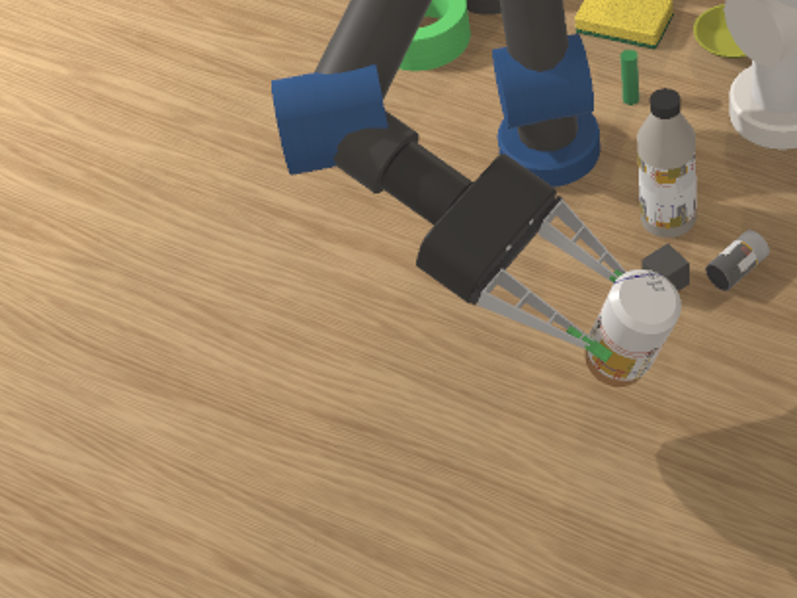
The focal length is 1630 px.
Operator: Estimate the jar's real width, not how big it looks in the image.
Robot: 0.2 feet.
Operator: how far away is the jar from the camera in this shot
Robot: 4.3 feet.
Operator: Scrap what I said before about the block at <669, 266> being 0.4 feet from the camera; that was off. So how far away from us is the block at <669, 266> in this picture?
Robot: 5.3 feet.
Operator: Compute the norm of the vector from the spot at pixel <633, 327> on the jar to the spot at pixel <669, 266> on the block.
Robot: 1 foot.
